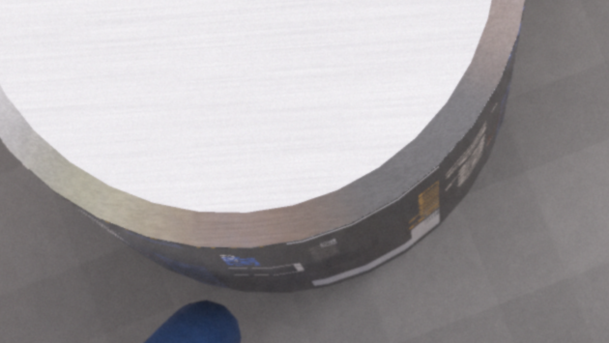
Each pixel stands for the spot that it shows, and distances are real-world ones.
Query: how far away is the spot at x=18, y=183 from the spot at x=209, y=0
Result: 11.7 centimetres
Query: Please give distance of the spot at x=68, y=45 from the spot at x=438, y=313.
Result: 12.2 centimetres
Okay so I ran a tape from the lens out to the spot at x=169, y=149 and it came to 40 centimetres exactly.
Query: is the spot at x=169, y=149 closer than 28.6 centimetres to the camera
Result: no
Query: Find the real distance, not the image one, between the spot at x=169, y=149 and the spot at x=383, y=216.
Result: 3.3 centimetres
